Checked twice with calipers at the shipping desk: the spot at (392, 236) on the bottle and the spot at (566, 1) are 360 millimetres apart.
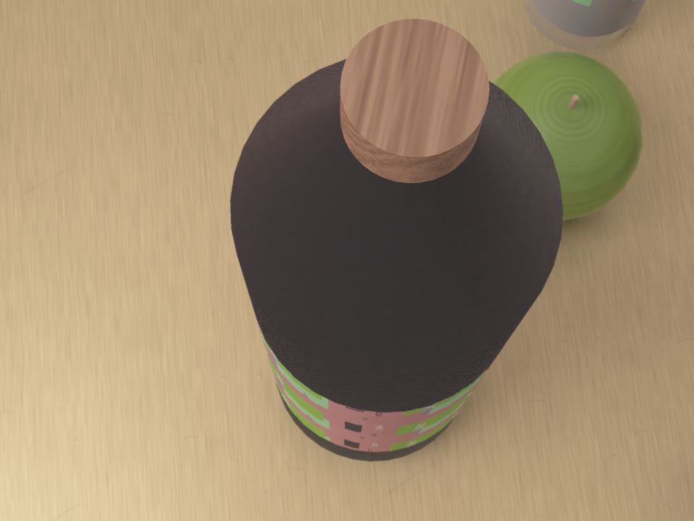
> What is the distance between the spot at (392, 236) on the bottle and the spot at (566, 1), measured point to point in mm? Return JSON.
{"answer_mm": 360}
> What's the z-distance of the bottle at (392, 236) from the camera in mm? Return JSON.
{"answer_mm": 317}
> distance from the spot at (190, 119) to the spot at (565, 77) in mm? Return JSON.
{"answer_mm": 209}
